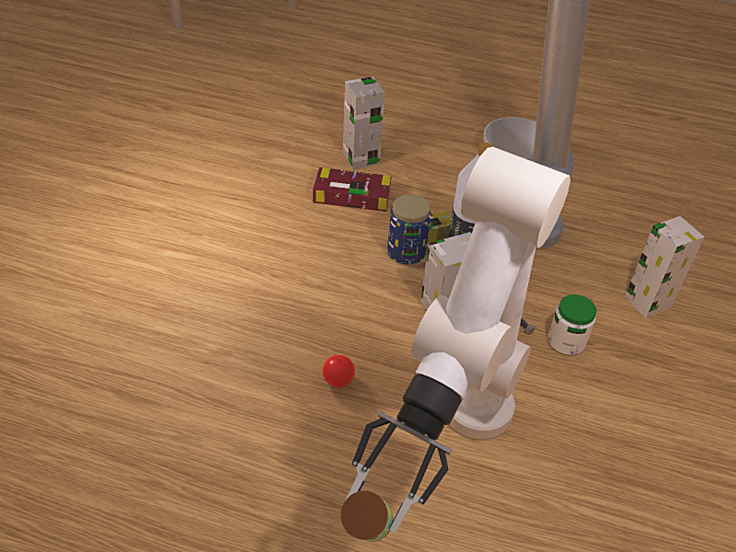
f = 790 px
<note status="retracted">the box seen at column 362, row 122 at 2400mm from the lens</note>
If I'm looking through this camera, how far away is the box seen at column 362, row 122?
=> approx. 1868mm
